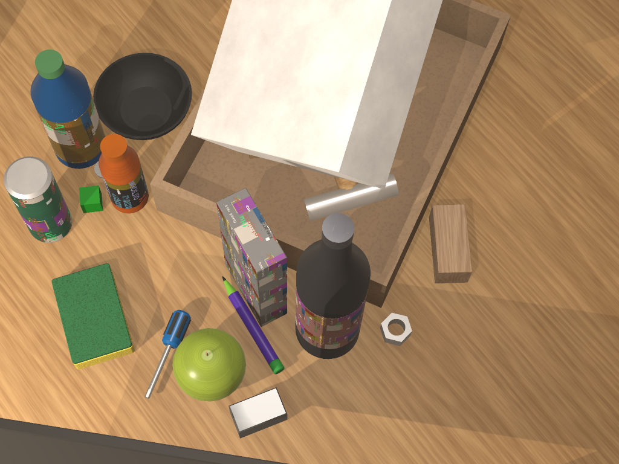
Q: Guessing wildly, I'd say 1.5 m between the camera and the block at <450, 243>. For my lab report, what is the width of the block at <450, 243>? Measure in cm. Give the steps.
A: Depth ≈ 129.9 cm
Endpoints: (432, 245), (468, 242)
Apparent size = √((468 - 432)² + (245 - 242)²) = 36 px
Focal length ≈ 1100 px
True size = depth × apparent size / focal length = 129.9 × 36 / 1100 = 4.3 cm
